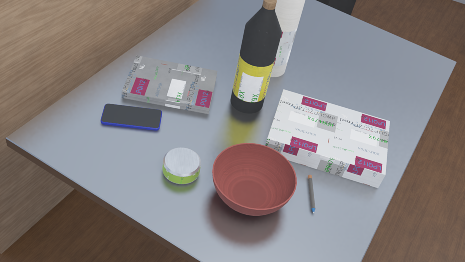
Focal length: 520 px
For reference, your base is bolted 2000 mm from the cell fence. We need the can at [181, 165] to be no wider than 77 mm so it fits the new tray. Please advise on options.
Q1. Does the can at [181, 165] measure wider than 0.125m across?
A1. no

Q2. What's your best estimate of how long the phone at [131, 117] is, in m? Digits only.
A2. 0.141

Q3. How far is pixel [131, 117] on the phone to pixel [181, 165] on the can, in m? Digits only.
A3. 0.209

